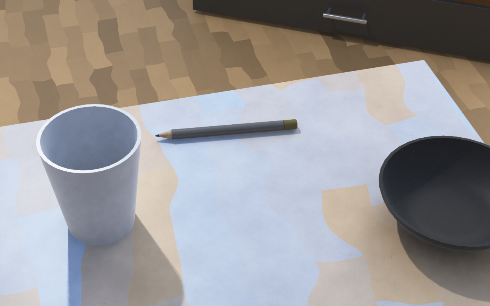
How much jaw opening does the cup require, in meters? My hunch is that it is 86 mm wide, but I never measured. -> 0.076 meters
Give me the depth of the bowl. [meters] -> 0.764 meters
